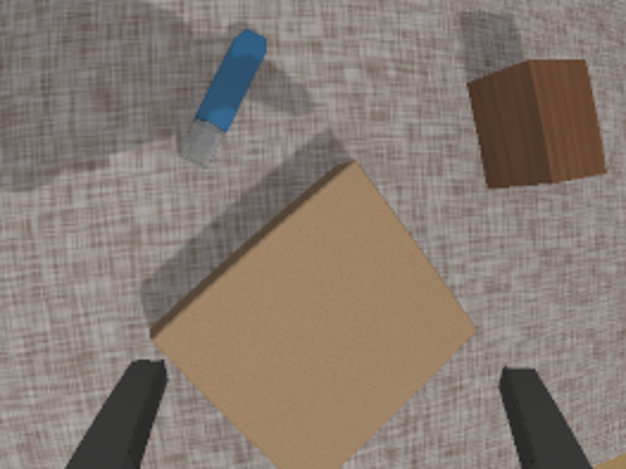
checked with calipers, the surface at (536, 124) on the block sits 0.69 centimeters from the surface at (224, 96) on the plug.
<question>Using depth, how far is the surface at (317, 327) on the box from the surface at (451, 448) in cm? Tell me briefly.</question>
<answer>I'd say 10.6 centimeters.</answer>
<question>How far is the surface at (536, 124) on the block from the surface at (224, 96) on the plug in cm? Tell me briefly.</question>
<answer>0.69 centimeters can't be right. It looks like about 12.3 centimeters.</answer>
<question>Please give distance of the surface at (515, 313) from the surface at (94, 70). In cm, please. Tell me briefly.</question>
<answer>~22 centimeters</answer>
